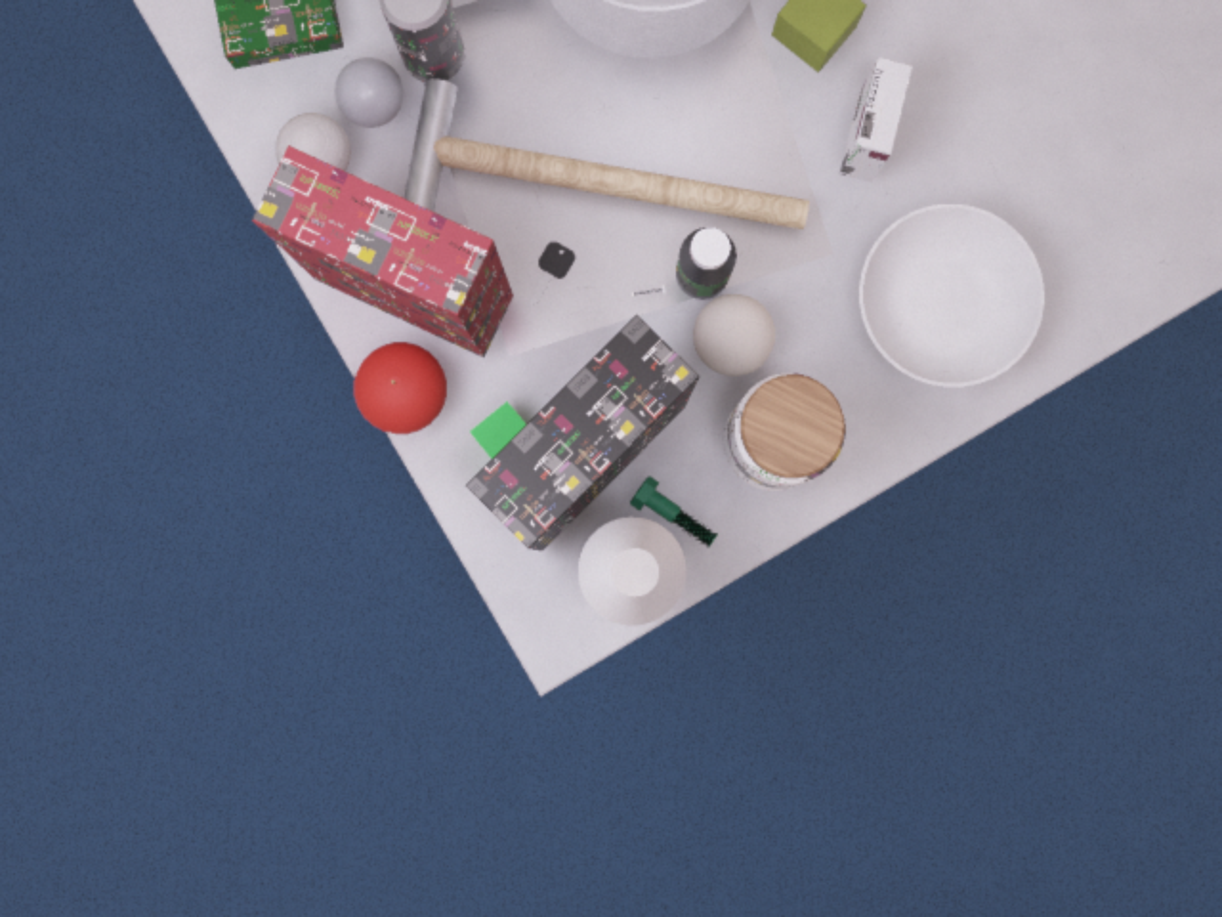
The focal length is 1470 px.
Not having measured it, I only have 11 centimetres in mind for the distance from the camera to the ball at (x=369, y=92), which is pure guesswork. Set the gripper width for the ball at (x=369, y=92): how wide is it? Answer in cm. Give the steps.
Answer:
Depth ≈ 120.2 cm
Opposite edges: (335, 92), (403, 92)
Span in the image = 403 - 335 = 68 px
Physical span = depth · span in the image / focal length = 120.2 · 68 / 1470 = 5.6 cm
